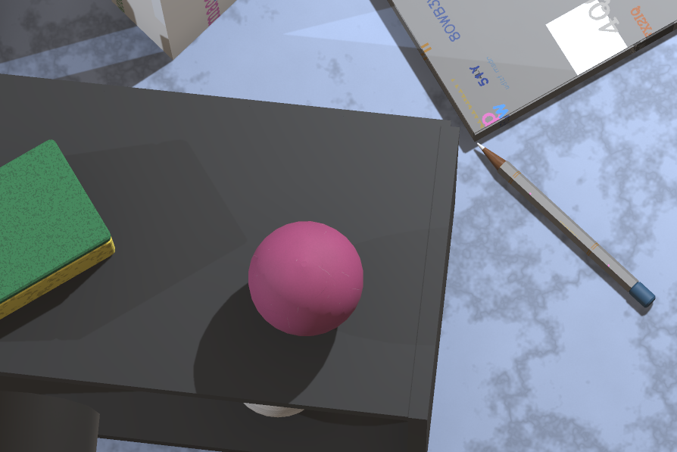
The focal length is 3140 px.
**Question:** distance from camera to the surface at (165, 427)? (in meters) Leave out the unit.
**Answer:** 1.82

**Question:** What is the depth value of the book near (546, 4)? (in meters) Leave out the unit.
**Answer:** 1.88

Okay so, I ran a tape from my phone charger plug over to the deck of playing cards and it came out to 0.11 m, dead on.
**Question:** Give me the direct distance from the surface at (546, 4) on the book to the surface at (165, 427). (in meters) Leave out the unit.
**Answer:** 0.34

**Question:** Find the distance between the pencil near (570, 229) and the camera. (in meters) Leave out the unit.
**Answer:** 1.85

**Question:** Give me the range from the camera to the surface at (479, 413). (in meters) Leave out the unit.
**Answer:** 1.83

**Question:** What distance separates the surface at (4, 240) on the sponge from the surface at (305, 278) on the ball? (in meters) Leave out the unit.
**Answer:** 0.17

